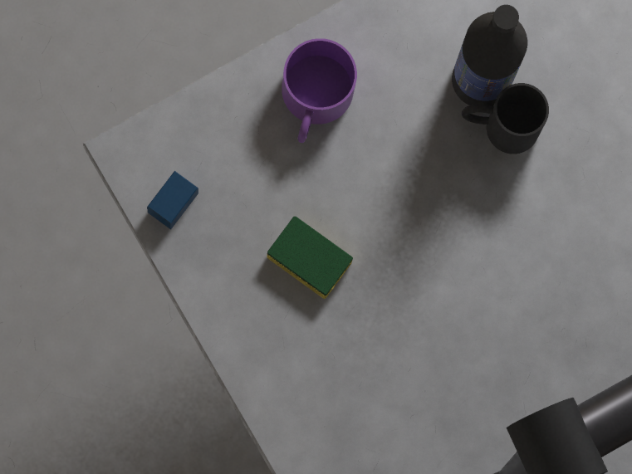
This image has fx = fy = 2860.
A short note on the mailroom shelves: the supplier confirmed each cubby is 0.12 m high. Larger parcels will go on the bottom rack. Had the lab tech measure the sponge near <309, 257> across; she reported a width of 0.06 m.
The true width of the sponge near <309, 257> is 0.06 m.
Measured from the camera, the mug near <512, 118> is 3.42 m away.
